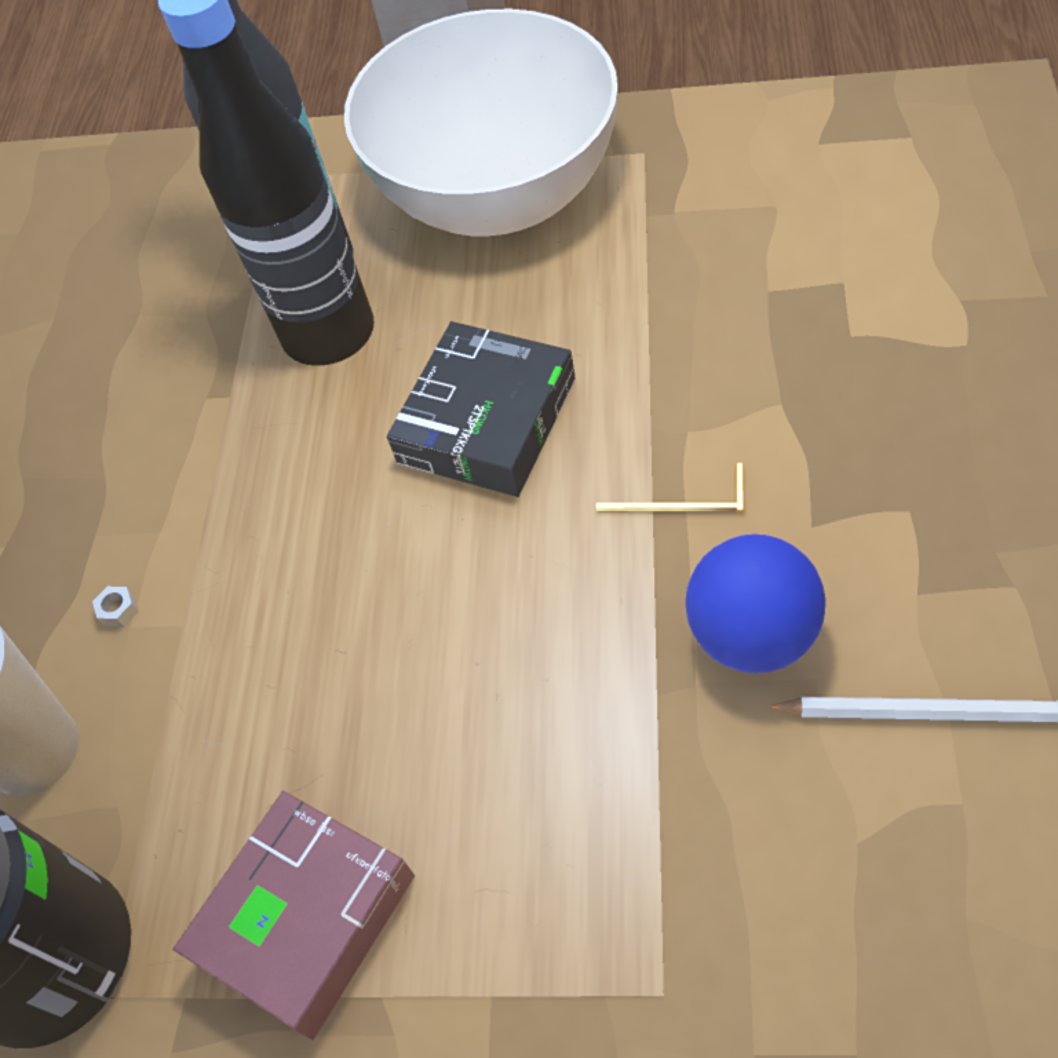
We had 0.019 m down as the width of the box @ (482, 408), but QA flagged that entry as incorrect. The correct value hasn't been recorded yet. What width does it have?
approx. 0.081 m
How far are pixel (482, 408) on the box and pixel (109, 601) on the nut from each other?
approx. 0.228 m
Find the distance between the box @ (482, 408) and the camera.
approx. 0.673 m
